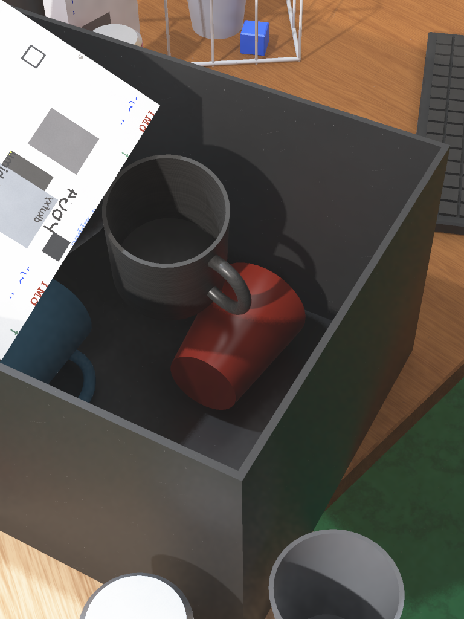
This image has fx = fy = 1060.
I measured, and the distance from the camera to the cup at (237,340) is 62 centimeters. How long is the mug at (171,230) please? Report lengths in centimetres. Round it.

10 centimeters

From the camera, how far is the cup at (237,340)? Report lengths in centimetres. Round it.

62 centimeters

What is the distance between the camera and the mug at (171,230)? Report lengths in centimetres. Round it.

65 centimeters

